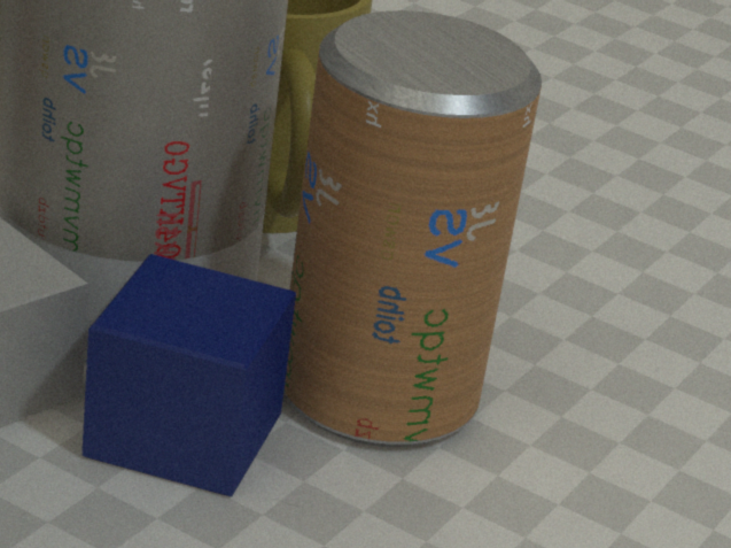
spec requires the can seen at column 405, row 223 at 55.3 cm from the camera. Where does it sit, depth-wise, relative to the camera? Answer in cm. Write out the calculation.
Physical size ≈ 13.3 cm
Edge pixels: (358, 441), (440, 14)
Size in pixels = √((440 - 358)² + (441 - 14)²) = 435 px
Focal length ≈ 1870 px
Distance from the camera = focal length × physical size / size in pixels = 1870 × 13.3 / 435 = 57.2 cm
